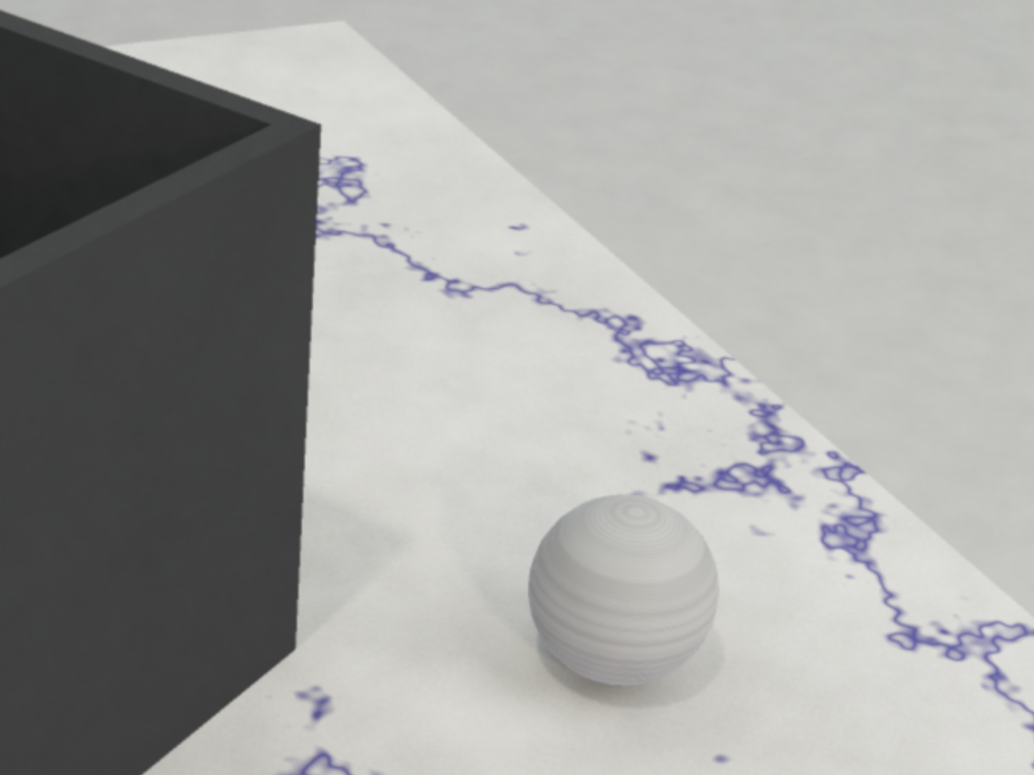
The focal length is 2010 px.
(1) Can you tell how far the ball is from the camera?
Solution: 40 centimeters
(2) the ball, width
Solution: 3.9 centimeters
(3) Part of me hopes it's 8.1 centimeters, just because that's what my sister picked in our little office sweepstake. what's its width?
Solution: 3.9 centimeters
